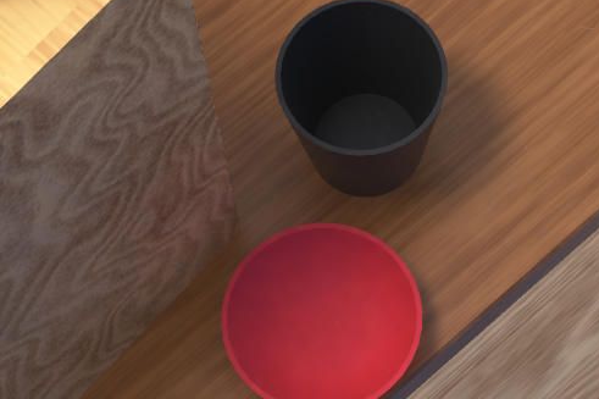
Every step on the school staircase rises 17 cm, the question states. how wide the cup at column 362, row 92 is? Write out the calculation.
Distance ≈ 139.8 cm
Opposite edges: (295, 133), (442, 50)
Size in pixels = √((442 - 295)² + (133 - 50)²) = 169 px
Focal length ≈ 2660 px
True size = distance · size in pixels / focal length = 139.8 · 169 / 2660 = 8.9 cm
